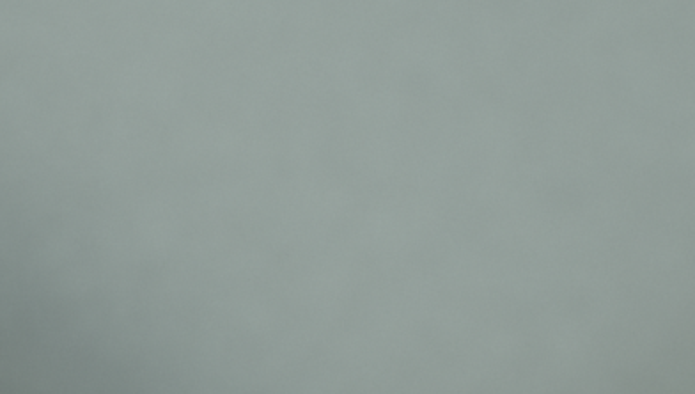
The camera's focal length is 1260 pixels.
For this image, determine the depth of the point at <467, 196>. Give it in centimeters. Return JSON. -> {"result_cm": 22.6}
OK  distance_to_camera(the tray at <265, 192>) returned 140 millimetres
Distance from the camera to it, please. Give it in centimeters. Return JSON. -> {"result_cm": 14}
